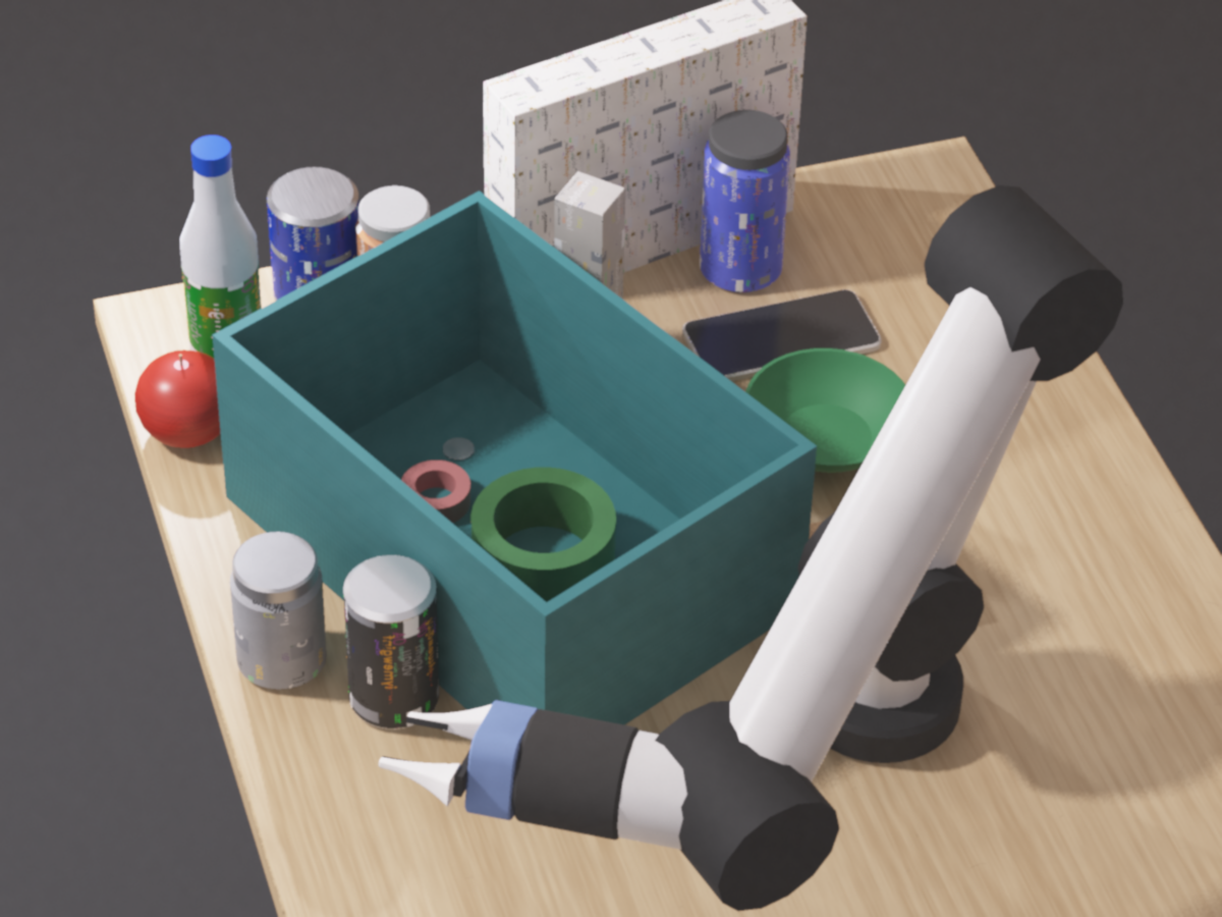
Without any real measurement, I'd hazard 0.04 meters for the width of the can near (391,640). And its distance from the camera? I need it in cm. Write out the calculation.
Physical span: about 6.5 cm
Edge pixels: (346, 643), (437, 641)
Apparent span = sqrt((437 - 346)^2 + (643 - 641)^2) = 91 px
Focal length: about 3430 px
Depth = focal length * physical span / apparent span = 3430 * 6.5 / 91 = 245.0 cm
